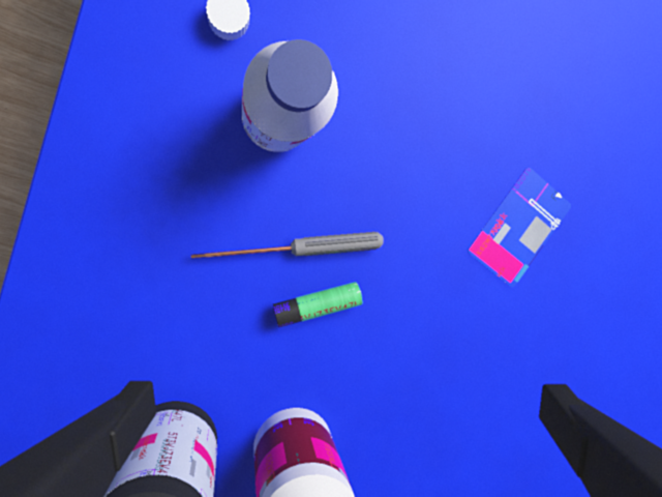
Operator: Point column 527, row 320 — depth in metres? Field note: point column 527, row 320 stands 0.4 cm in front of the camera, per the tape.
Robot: It looks closer to 0.395m, so I'd double-check that 0.4 cm.
